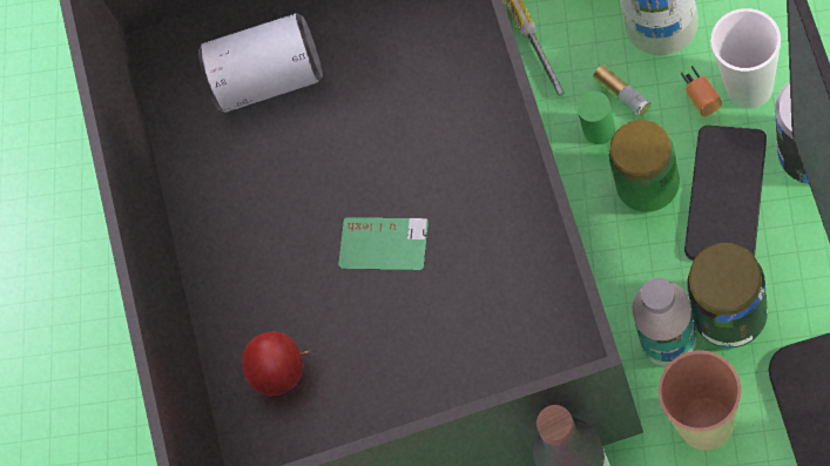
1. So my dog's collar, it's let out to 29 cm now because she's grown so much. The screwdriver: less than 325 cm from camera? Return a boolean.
true
